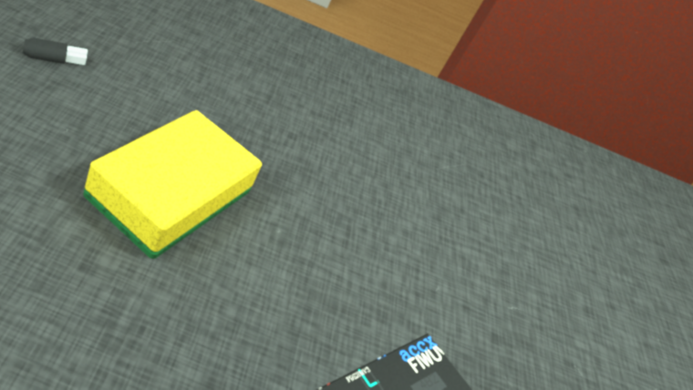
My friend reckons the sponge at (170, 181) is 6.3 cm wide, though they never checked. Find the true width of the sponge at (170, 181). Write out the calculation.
Depth ≈ 43.2 cm
Opposite edges: (142, 137), (203, 223)
Size in pixels = √((203 - 142)² + (223 - 137)²) = 105 px
Focal length ≈ 680 px
Physical size = depth · size in pixels / focal length = 43.2 · 105 / 680 = 6.7 cm
